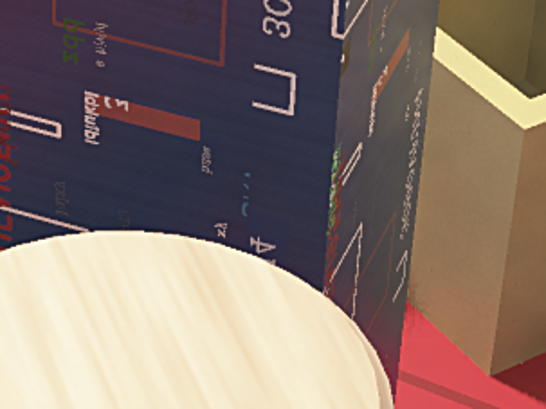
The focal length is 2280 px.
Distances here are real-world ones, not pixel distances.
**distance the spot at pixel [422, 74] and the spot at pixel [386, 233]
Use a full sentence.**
Measured point to point, the spot at pixel [422, 74] and the spot at pixel [386, 233] are 3 centimeters apart.

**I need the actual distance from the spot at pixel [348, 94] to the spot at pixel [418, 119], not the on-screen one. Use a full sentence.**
The segment joining the spot at pixel [348, 94] and the spot at pixel [418, 119] has a length of 6.2 centimeters.

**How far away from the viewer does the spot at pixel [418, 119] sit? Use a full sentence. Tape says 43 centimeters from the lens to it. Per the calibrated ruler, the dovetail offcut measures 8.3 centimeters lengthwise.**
The camera depth at the spot at pixel [418, 119] is 43 centimeters.

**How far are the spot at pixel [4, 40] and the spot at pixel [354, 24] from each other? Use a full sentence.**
Measured point to point, the spot at pixel [4, 40] and the spot at pixel [354, 24] are 6.1 centimeters apart.

